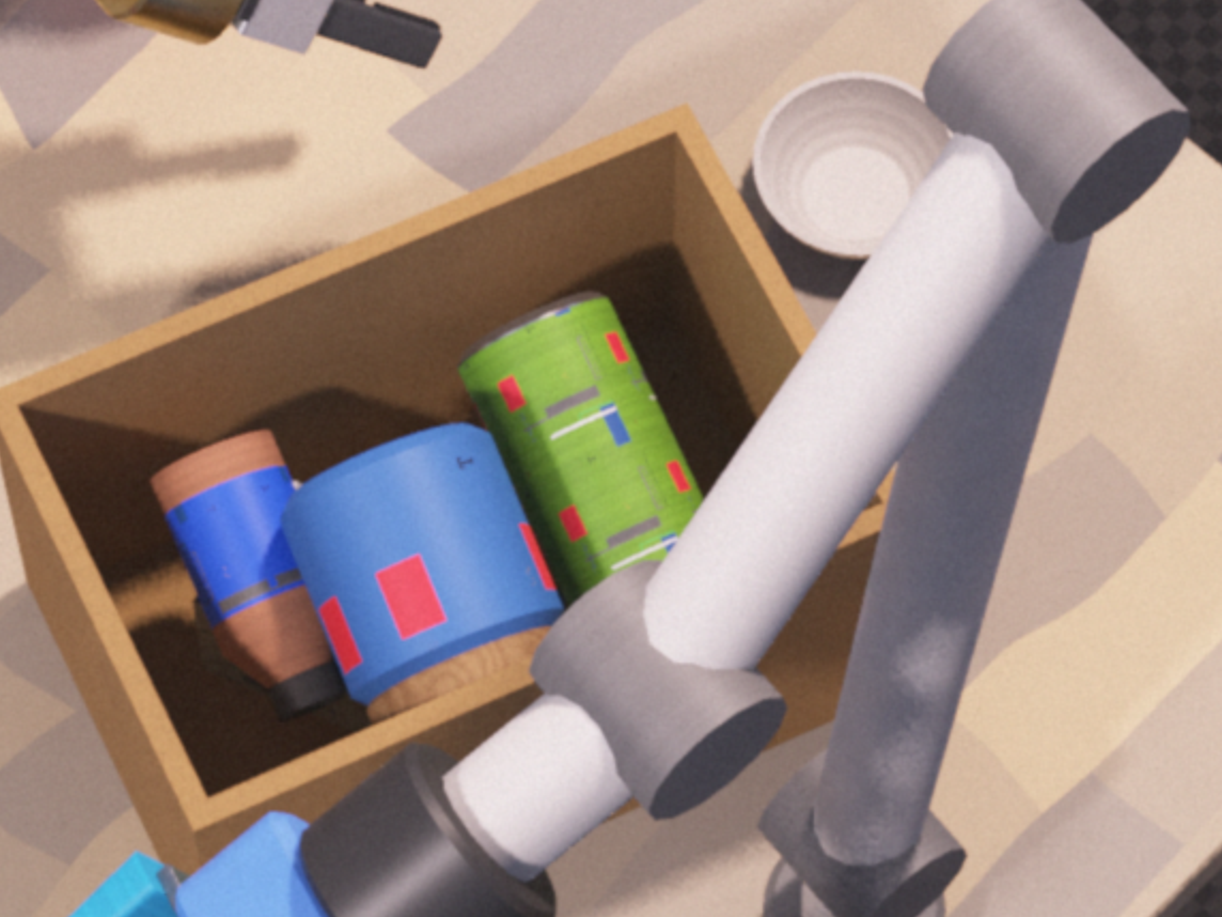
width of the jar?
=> 0.09 meters.
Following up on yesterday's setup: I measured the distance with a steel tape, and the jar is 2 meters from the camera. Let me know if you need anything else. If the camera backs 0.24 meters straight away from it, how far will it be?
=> 2.24 meters.
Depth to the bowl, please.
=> 2.28 meters.
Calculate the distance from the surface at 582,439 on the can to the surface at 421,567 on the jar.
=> 0.1 meters.
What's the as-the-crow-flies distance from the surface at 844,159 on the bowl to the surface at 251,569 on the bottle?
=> 0.37 meters.
